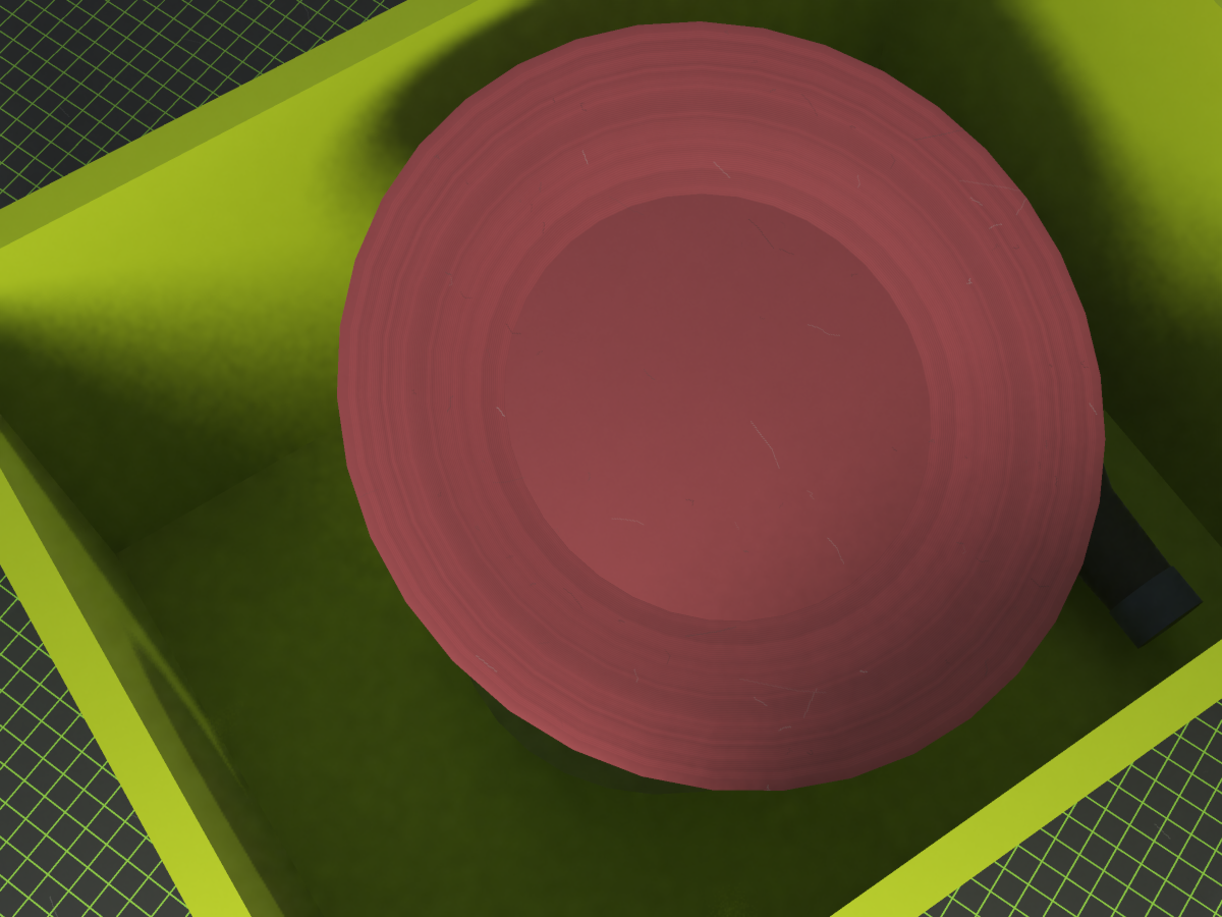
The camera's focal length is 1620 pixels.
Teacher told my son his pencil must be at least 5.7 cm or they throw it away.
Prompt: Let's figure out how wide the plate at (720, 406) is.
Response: 23.2 cm

